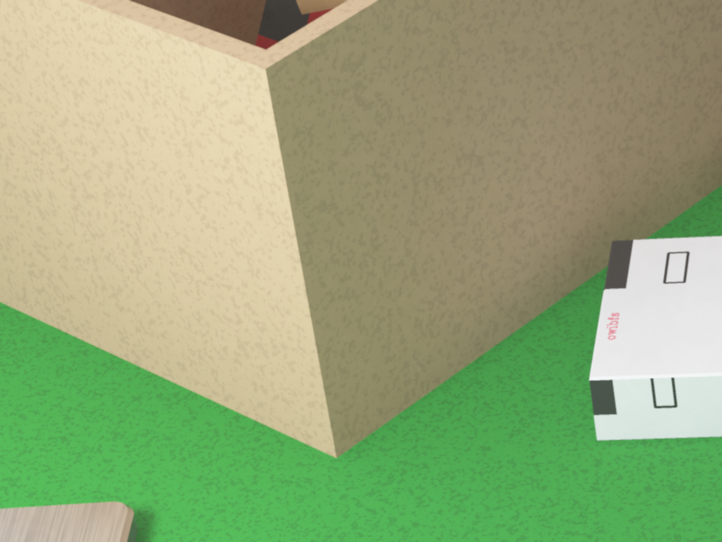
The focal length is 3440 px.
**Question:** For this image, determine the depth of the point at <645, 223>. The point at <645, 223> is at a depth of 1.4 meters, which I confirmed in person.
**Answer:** 1.4 meters

